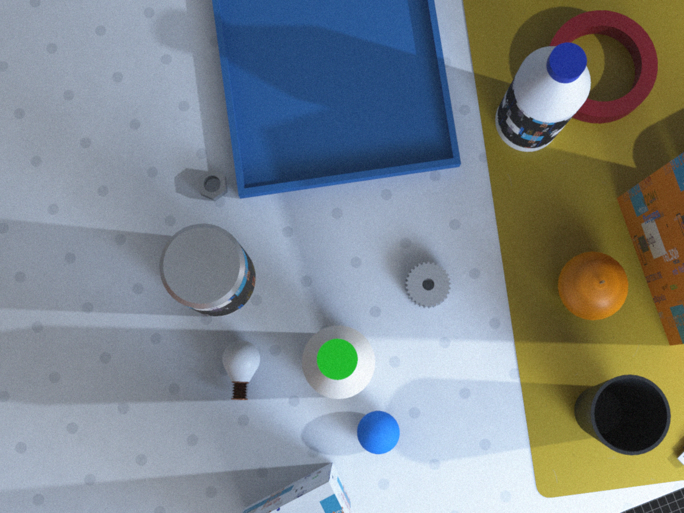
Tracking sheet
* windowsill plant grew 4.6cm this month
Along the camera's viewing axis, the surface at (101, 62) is 100.4cm out.
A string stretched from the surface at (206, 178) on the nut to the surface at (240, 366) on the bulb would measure 18.6cm.
